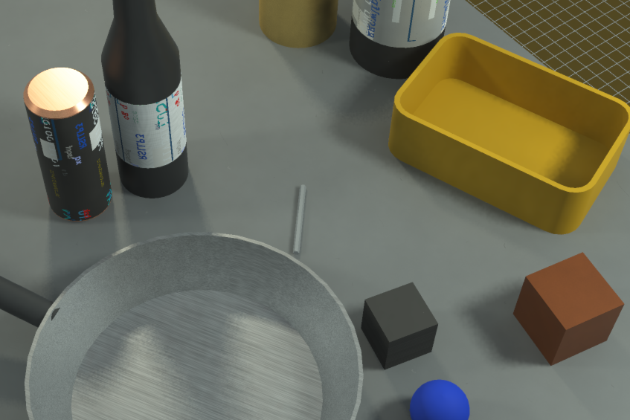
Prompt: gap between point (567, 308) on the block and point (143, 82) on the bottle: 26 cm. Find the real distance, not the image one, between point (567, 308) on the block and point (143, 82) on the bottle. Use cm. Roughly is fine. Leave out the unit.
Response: 26

